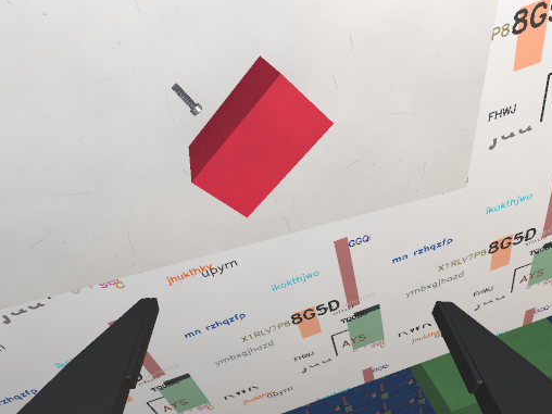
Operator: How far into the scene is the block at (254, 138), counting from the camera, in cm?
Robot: 19.7 cm
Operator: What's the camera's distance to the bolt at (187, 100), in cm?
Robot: 22.5 cm
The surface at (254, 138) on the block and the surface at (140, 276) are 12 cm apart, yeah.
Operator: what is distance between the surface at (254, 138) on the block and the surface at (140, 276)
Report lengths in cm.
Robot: 12 cm
